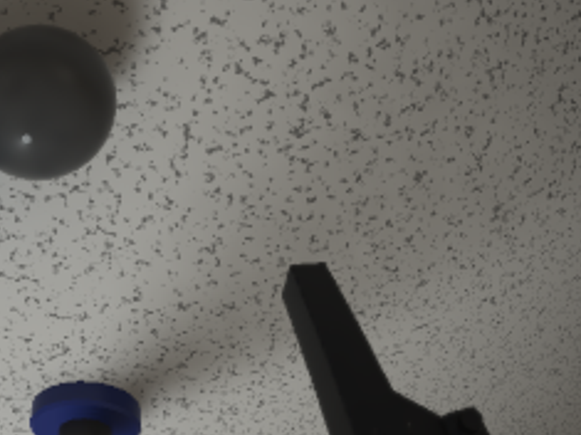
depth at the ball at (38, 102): 16.3 cm.
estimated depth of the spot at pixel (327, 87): 26.6 cm.
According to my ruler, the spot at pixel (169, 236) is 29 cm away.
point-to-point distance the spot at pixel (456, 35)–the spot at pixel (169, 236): 19.6 cm.
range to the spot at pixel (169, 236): 29 cm.
